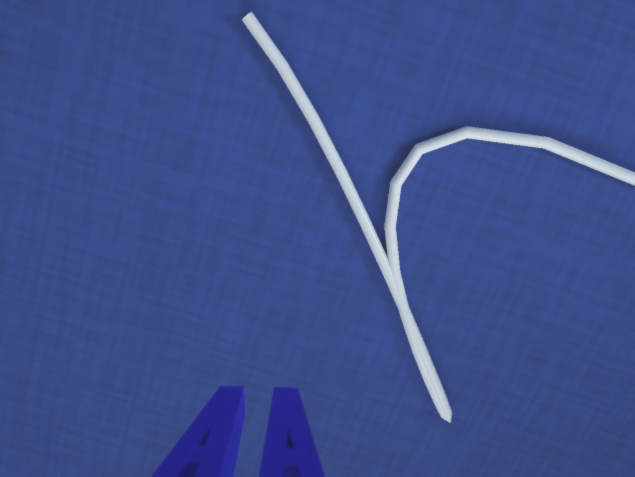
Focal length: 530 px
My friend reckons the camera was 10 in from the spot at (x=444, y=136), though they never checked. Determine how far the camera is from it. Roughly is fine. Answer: 8 in.
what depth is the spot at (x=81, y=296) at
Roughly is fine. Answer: 9 in.
